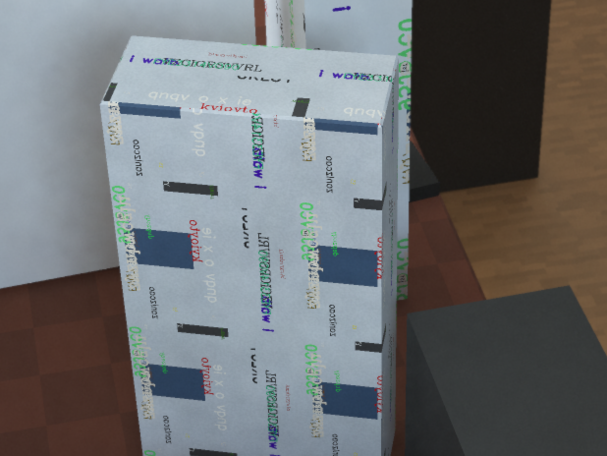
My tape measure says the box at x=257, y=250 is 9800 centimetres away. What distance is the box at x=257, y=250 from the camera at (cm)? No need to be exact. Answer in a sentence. It looks closer to 55 centimetres, so I'd double-check that 9800 centimetres.
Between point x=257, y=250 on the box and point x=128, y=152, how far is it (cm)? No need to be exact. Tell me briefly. 5 centimetres
